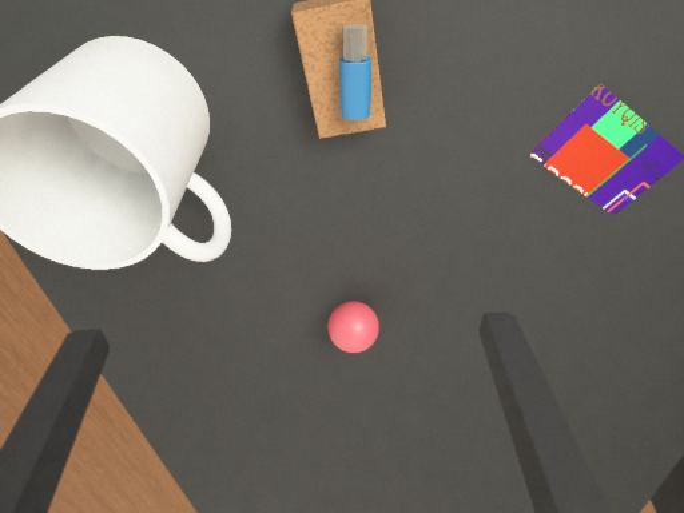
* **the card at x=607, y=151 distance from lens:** 30 cm.
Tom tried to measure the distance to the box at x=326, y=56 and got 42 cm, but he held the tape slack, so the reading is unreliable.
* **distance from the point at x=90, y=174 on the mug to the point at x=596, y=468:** 62 cm.
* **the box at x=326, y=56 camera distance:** 24 cm.
